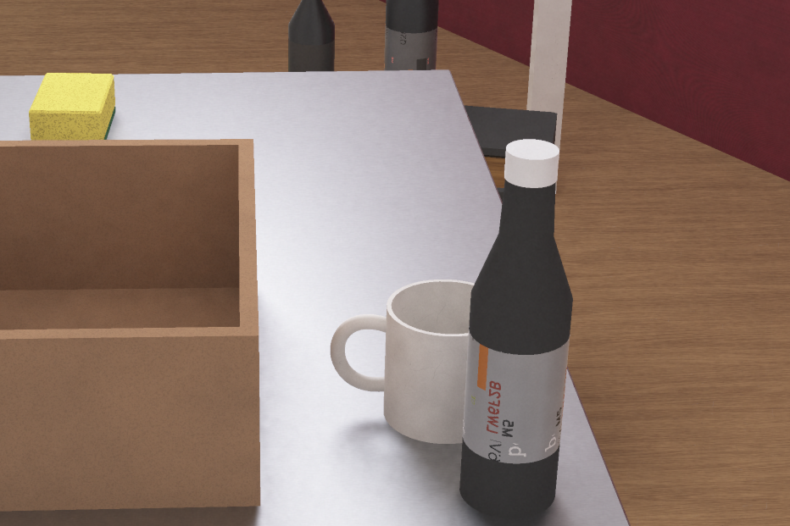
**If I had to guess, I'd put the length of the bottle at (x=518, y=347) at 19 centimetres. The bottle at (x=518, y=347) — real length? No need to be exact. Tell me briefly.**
It's about 24 centimetres long.

